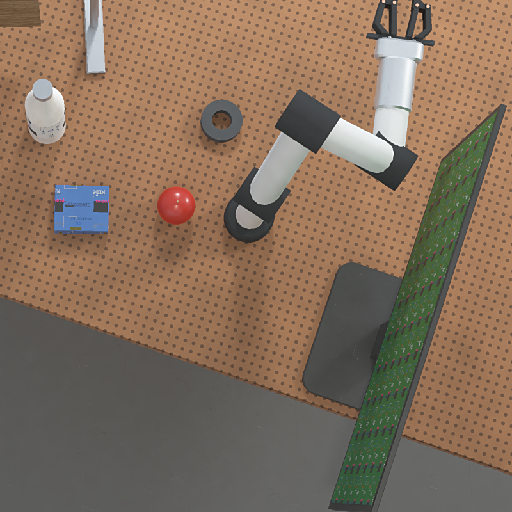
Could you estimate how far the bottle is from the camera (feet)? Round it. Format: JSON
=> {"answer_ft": 8}
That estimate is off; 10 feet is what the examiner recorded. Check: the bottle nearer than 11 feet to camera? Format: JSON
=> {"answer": true}
